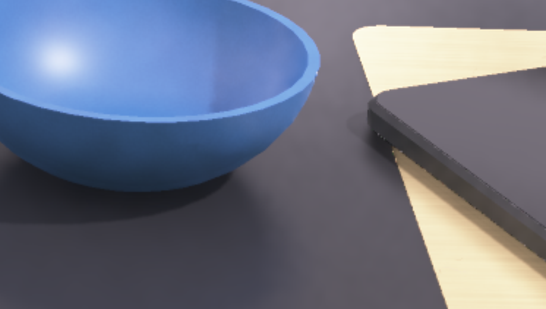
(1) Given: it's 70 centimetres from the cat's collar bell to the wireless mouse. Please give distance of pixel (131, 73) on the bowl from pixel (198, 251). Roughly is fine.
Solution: 9 centimetres
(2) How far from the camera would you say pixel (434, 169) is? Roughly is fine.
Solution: 74 centimetres
